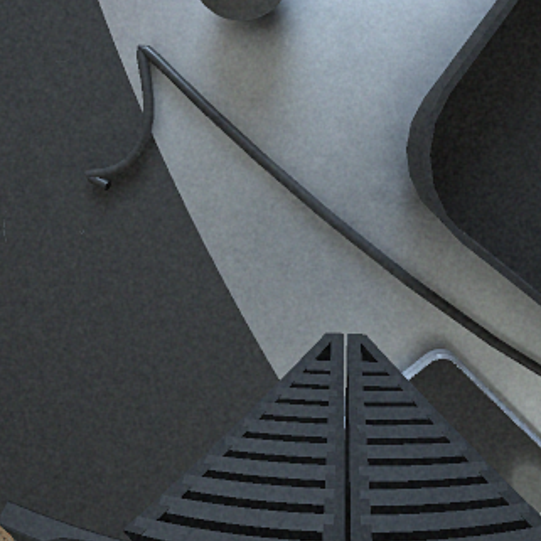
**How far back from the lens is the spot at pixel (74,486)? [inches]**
11.2 inches.

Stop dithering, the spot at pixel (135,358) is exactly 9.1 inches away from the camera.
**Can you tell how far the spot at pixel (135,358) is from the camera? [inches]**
9.1 inches.

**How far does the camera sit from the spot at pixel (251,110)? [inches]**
7.1 inches.

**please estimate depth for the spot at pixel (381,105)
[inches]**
6.7 inches.

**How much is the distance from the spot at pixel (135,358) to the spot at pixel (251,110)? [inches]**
5.7 inches.

